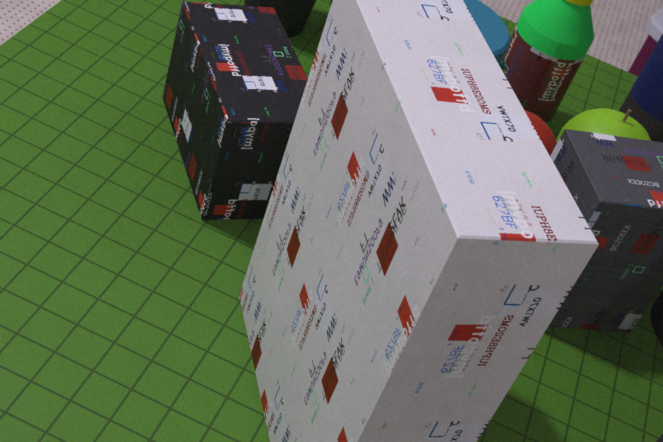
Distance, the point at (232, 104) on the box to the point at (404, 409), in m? ~0.253 m.
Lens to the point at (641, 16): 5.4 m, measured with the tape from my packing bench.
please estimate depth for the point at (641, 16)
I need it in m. 5.4 m.
